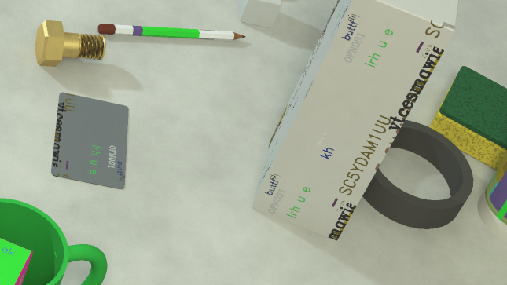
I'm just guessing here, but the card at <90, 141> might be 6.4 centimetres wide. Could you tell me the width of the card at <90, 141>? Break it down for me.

Depth ~ 101.0 cm
Opposite edges: (55, 137), (125, 144)
Apparent size = sqrt((125 - 55)**2 + (144 - 137)**2) = 70 px
Focal length ~ 1370 px
Real size = depth * apparent size / focal length = 101.0 * 70 / 1370 = 5.2 cm
